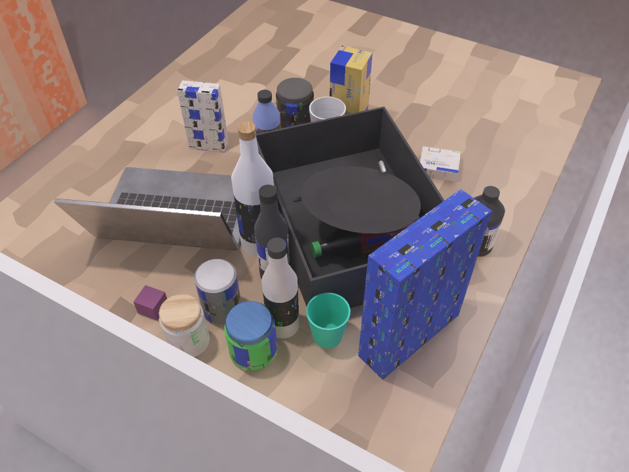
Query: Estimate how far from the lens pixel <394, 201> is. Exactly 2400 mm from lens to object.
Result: 2400 mm
